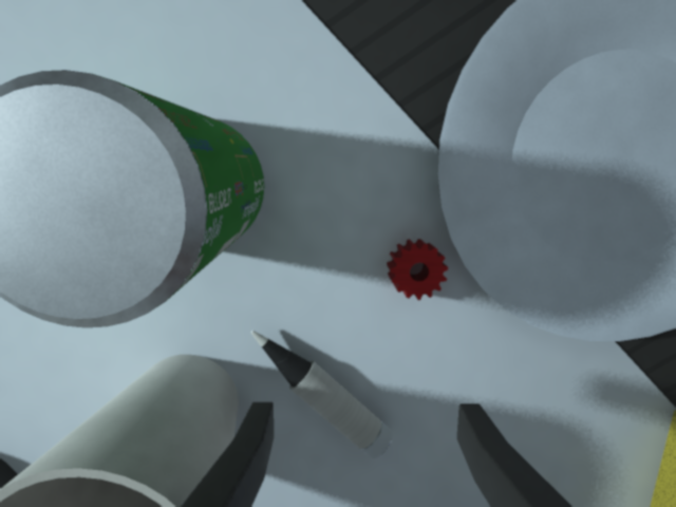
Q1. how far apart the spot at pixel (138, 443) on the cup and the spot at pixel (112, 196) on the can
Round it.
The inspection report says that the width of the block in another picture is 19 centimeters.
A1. 9 centimeters

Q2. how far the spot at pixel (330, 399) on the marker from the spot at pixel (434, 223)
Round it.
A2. 11 centimeters

